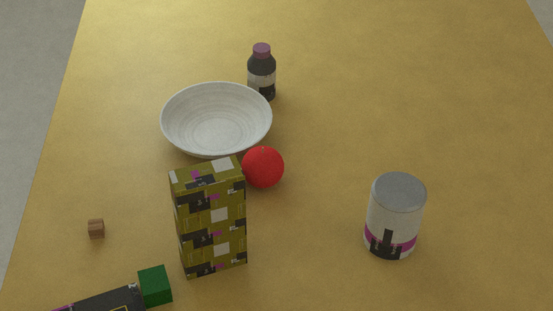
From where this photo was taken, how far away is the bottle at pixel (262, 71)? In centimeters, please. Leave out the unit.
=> 113.4
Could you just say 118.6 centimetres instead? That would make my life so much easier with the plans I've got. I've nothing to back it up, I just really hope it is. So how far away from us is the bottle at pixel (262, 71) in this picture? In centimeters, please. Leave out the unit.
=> 113.4
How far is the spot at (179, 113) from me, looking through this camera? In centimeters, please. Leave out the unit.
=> 113.1
